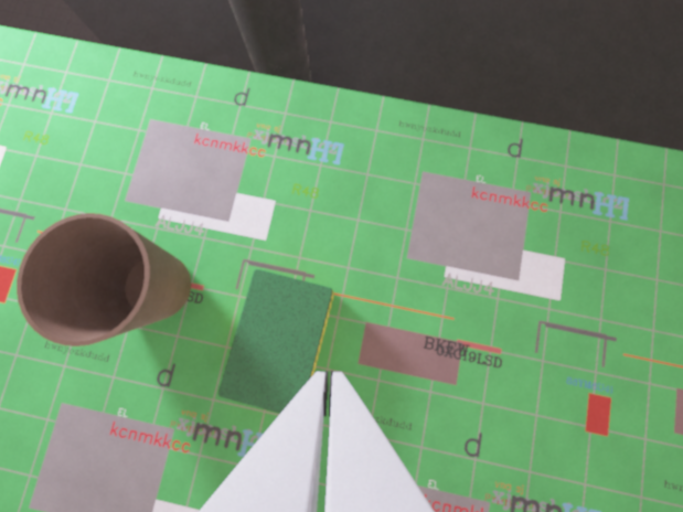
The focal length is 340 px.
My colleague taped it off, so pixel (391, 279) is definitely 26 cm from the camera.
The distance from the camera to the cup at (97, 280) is 23 cm.
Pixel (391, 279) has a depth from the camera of 26 cm.
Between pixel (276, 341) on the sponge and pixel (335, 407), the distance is 13 cm.
